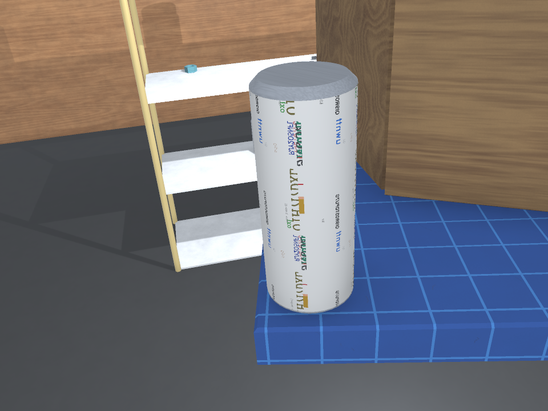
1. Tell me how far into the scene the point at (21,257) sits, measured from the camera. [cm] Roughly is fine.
The camera is 164cm from the point at (21,257).
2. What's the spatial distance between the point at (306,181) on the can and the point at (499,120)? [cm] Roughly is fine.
I'd say 18cm.
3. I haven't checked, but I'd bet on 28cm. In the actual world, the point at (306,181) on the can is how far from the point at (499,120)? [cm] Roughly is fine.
approx 18cm
